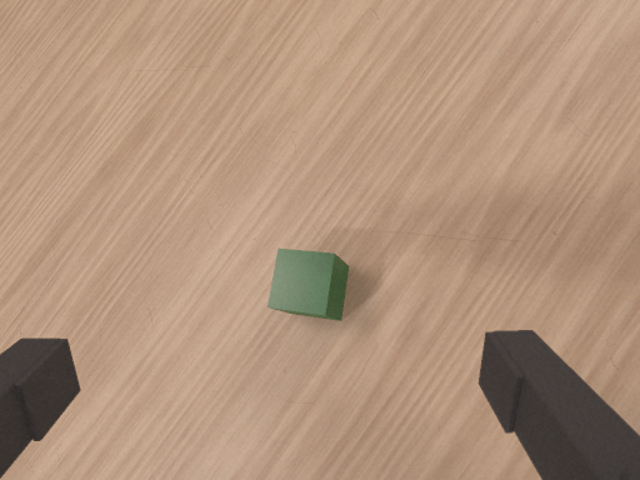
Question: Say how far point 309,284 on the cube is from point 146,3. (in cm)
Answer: 22.3 cm.

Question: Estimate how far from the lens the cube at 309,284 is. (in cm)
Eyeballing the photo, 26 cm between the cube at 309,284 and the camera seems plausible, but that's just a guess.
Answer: 15.4 cm.

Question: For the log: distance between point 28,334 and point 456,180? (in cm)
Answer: 22.7 cm.

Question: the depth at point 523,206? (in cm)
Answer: 16 cm.

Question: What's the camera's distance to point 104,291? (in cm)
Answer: 21 cm.

